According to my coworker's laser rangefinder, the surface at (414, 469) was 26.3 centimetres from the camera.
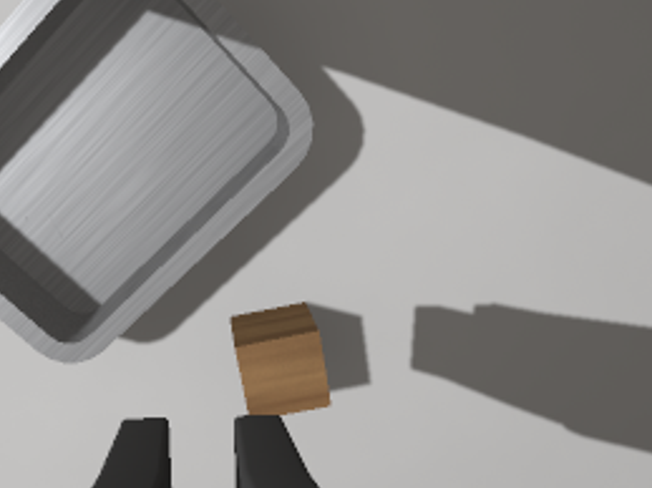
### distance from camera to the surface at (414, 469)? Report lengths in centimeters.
26.3 centimetres

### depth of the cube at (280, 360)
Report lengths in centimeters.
21.1 centimetres

